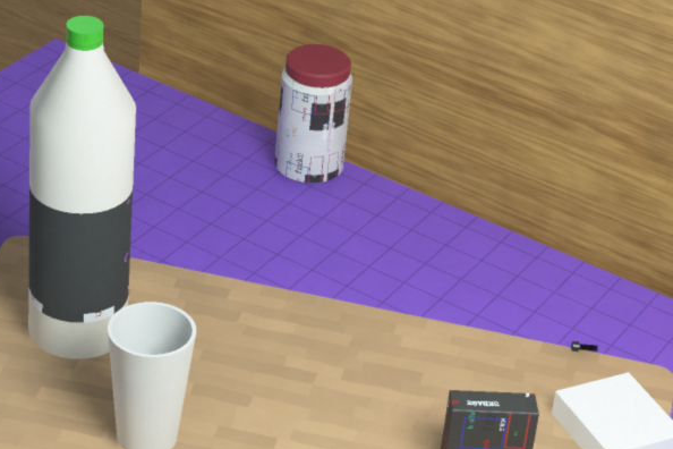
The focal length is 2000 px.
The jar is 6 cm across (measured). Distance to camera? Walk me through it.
Actual size ~ 6.0 cm, as given
Opposite edges: (279, 110), (347, 117)
Apparent size = sqrt((347 - 279)**2 + (117 - 110)**2) = 68 px
Distance from the camera = focal length * actual size / apparent size = 2000 * 6.0 / 68 = 176.5 cm
